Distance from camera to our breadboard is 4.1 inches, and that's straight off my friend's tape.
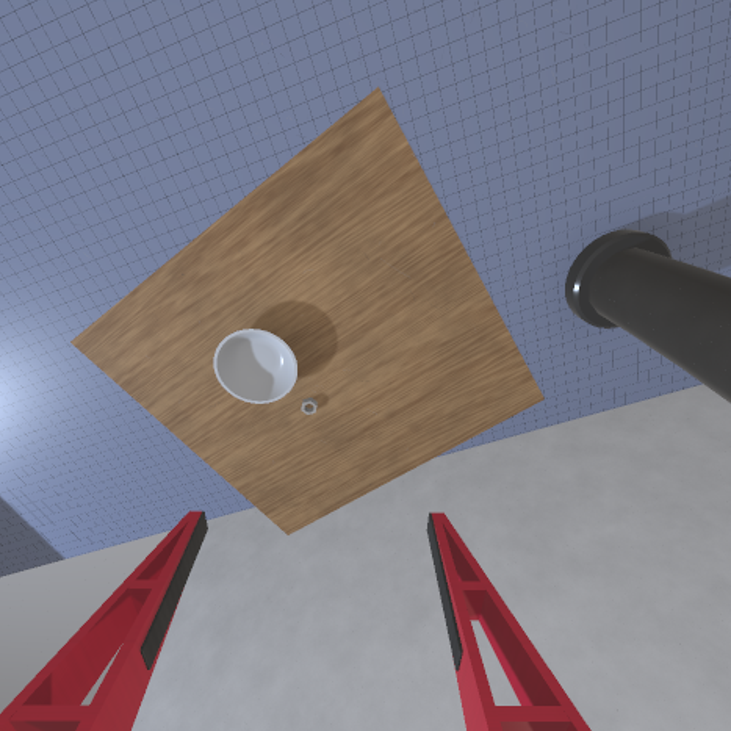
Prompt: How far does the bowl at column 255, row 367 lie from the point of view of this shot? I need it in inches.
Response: 16.9

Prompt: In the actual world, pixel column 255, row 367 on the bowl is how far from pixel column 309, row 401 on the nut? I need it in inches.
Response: 2.6

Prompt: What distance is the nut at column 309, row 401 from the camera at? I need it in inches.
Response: 17.6

